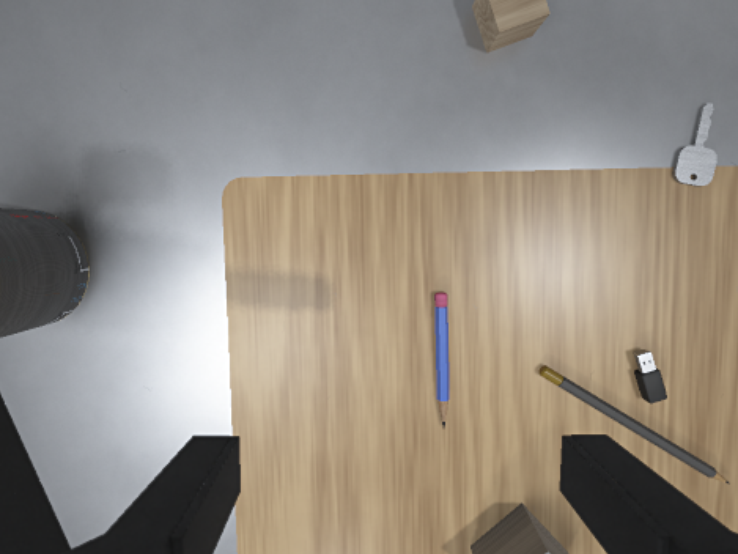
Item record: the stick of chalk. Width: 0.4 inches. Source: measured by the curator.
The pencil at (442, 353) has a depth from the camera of 11.1 inches.
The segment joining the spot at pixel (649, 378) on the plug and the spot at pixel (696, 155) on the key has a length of 5.4 inches.
